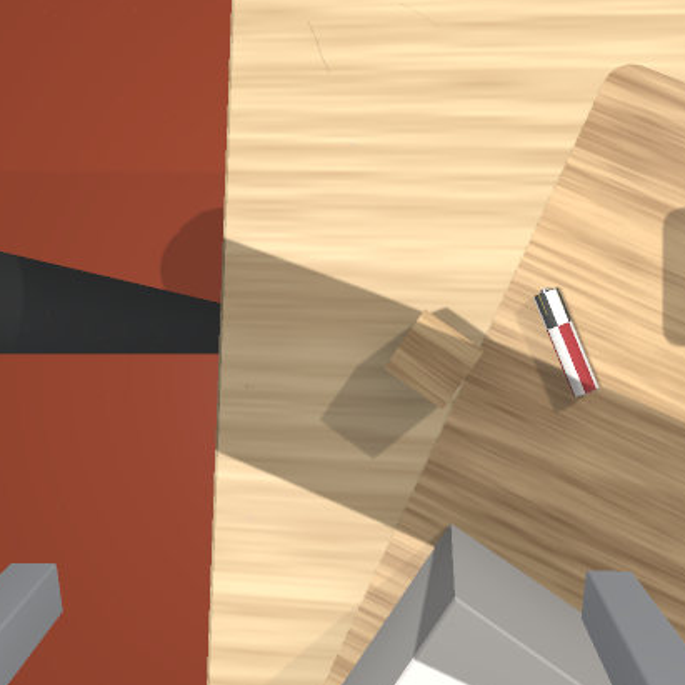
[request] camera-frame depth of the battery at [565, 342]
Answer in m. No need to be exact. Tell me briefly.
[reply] The depth of the battery at [565, 342] is 0.25 metres.
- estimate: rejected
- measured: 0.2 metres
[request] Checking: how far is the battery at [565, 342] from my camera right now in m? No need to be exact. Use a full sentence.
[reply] The distance from the camera to the battery at [565, 342] is 0.2 metres.
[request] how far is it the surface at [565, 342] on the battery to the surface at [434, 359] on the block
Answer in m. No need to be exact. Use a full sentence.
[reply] Measured in 3D, the distance from the surface at [565, 342] on the battery to the surface at [434, 359] on the block is 0.04 metres.
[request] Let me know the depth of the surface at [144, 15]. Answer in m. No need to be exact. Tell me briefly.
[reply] The surface at [144, 15] sits 1.06 metres from the camera.
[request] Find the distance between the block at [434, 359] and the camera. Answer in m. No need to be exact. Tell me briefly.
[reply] The block at [434, 359] sits 0.19 metres from the camera.
